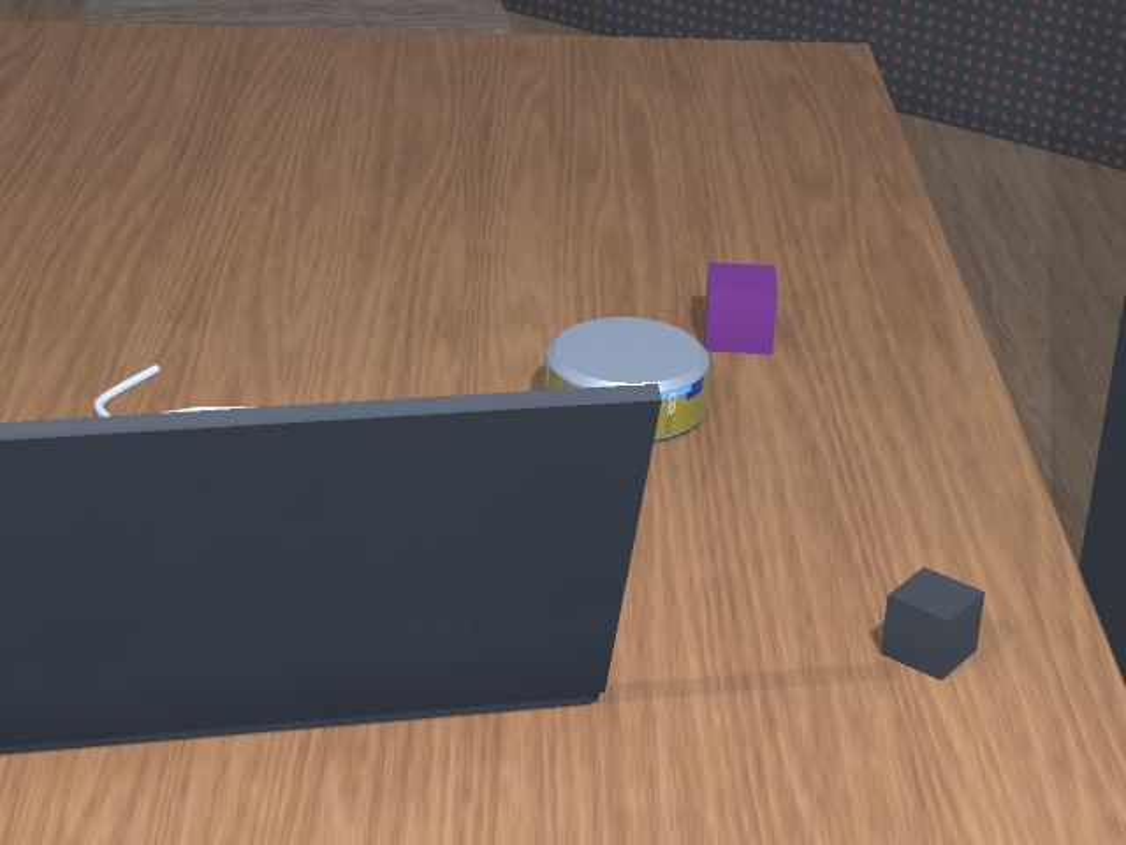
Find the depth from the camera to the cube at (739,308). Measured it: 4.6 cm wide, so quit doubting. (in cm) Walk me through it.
True size ~ 4.6 cm (your figure)
Edge pixels: (707, 306), (775, 310)
Apparent size = sqrt((775 - 707)**2 + (310 - 306)**2) = 68 px
Focal length ~ 2210 px
Distance from the camera = focal length * true size / apparent size = 2210 * 4.6 / 68 = 149.5 cm
